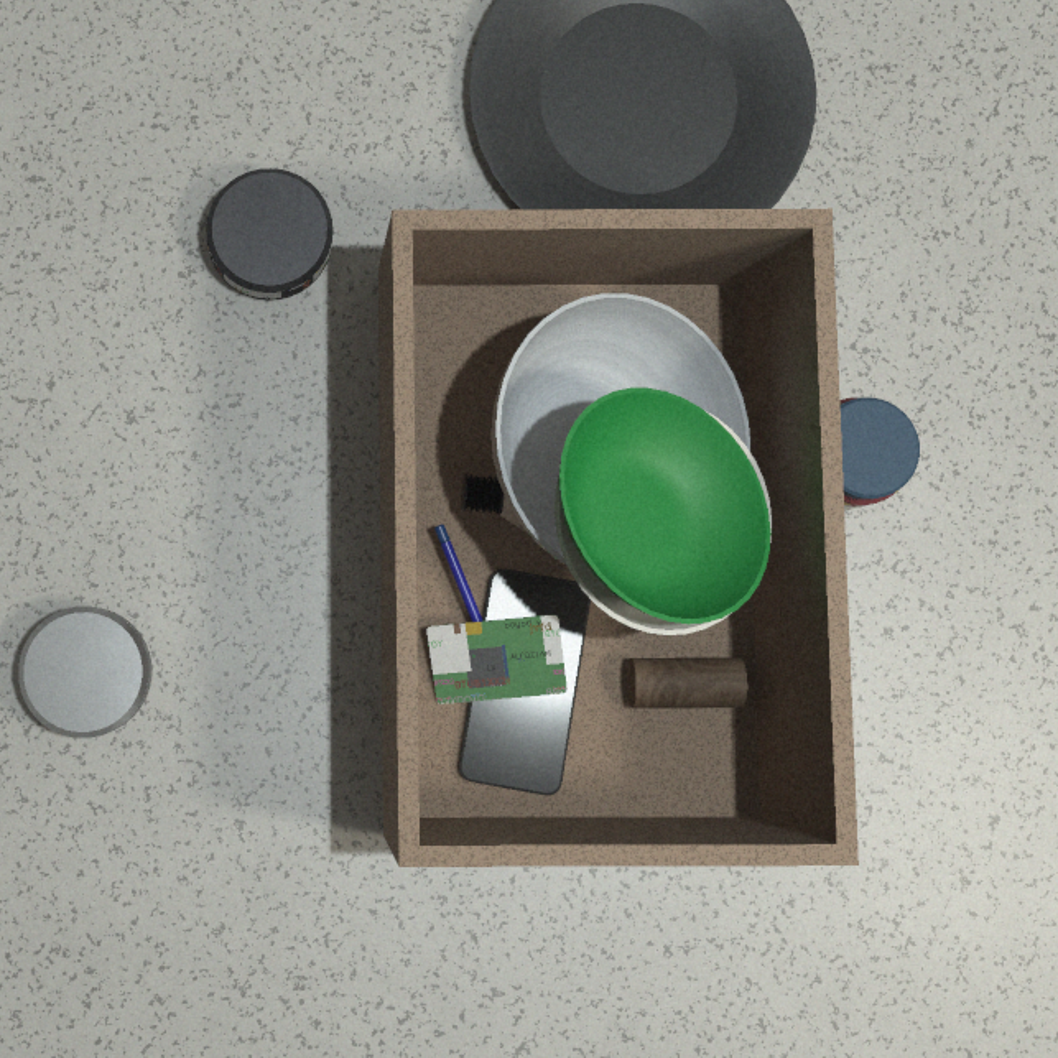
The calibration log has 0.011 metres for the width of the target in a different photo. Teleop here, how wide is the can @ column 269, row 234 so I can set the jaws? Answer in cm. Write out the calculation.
Distance ≈ 120.3 cm
Edges: (206, 234), (331, 234)
Apparent size = 331 - 206 = 125 px
Focal length ≈ 1800 px
True size = distance * apparent size / focal length = 120.3 * 125 / 1800 = 8.4 cm
